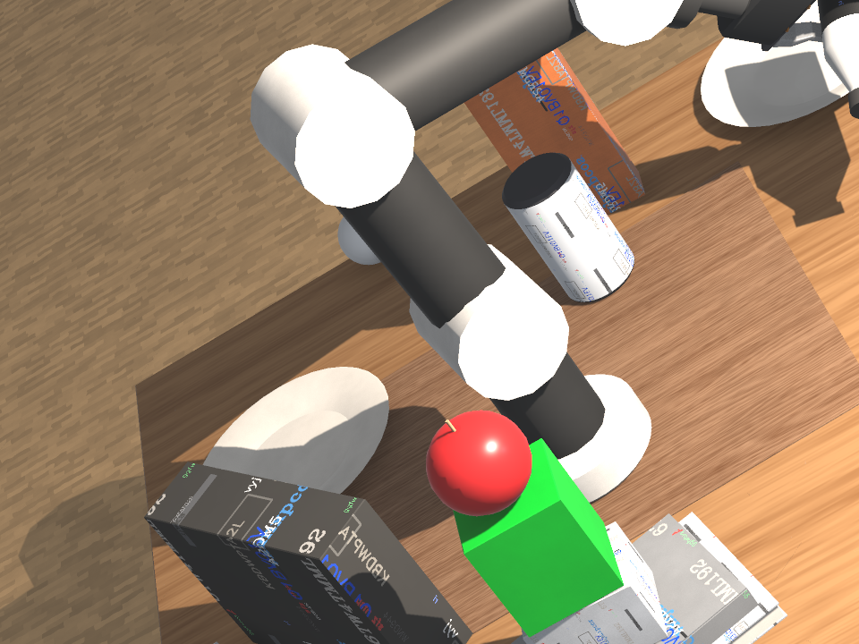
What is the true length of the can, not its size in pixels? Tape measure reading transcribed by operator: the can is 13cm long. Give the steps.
True size ≈ 13.0 cm (your figure)
There's nothing to calculate: the length is 13.0 cm.
